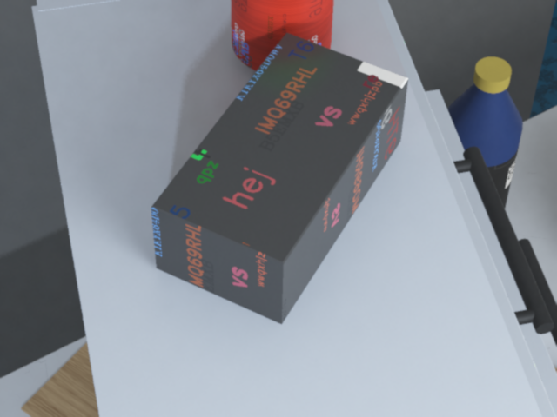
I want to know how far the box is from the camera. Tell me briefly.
Along the camera's viewing axis, the box is 71 cm out.

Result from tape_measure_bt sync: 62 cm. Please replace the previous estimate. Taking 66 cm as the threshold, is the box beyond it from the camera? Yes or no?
no

